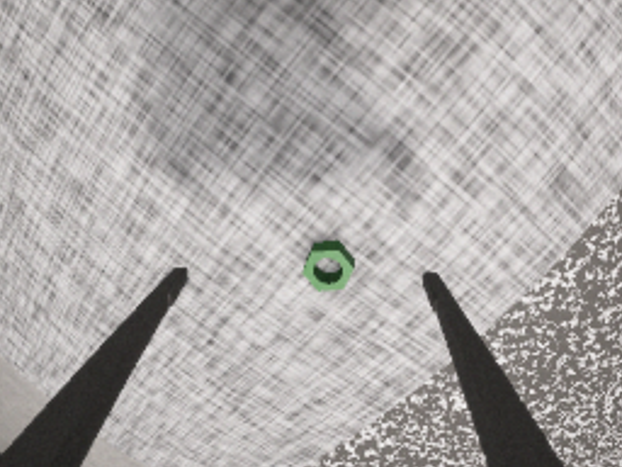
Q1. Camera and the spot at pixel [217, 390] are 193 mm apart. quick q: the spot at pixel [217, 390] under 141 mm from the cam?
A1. No

